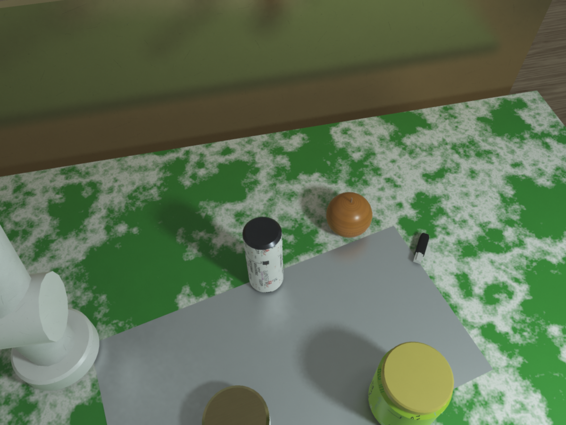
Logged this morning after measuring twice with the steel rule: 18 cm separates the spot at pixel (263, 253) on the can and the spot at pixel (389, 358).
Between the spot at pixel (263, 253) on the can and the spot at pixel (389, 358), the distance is 18 cm.
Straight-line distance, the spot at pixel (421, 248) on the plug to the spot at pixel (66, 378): 48 cm.
